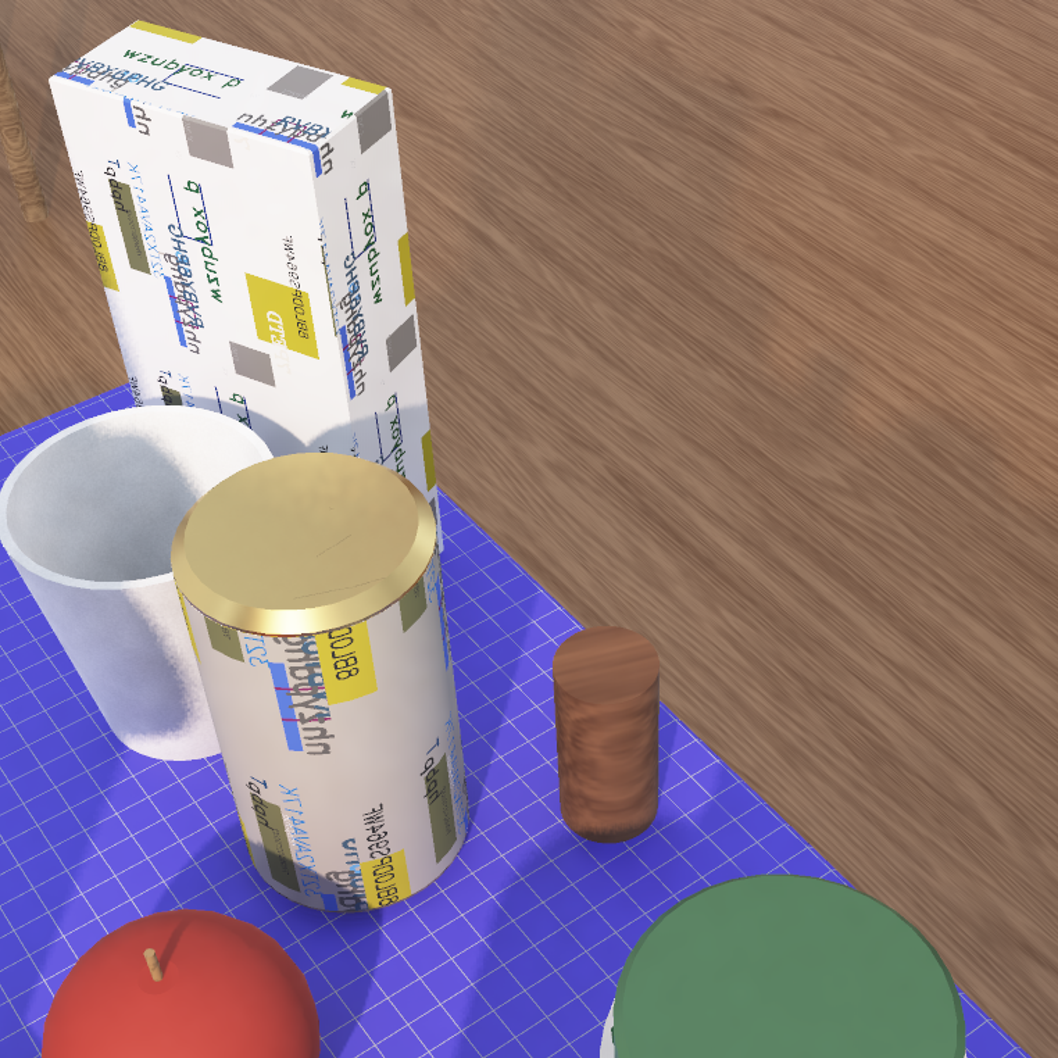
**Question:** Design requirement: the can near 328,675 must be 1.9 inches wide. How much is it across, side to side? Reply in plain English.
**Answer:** I'd say 2.5 inches.

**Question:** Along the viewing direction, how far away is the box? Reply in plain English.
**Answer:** Its depth is about 19 inches.

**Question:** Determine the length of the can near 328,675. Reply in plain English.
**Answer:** Looks like 5.2 inches.

